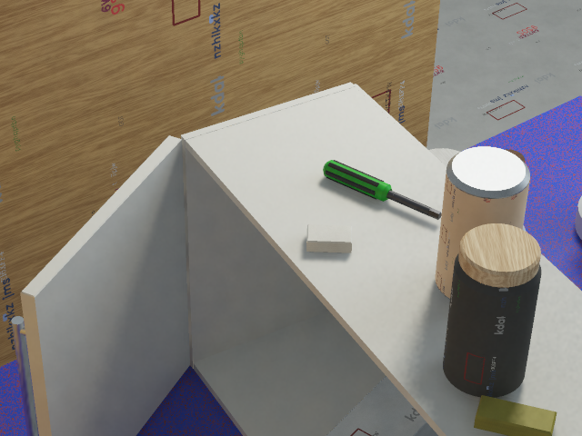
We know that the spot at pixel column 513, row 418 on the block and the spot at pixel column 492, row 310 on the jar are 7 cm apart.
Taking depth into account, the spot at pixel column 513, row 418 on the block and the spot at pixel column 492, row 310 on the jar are 7 cm apart.
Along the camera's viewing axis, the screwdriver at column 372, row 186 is 103 cm out.
